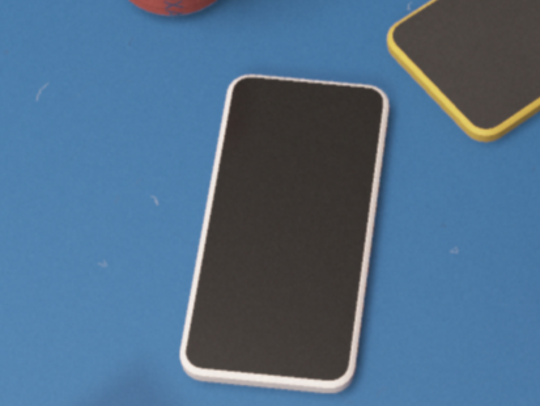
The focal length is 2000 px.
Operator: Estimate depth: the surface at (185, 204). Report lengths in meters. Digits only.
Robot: 0.84
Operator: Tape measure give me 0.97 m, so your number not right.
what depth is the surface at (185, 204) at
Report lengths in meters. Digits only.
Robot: 0.97
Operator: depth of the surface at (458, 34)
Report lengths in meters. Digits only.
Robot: 1
